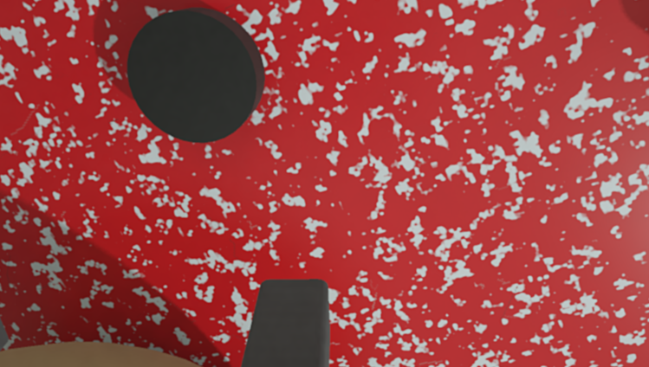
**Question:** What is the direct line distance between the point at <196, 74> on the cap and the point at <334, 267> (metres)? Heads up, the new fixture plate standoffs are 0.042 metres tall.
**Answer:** 0.083 metres

